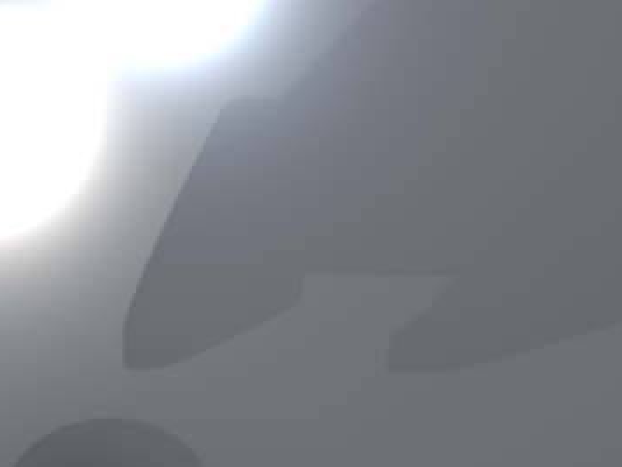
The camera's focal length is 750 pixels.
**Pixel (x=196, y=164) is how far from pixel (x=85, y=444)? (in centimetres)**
6.9 centimetres.

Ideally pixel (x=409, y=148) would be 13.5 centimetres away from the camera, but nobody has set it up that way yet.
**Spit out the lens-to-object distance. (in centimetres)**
13.4 centimetres.

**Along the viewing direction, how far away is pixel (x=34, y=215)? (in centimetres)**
12.9 centimetres.

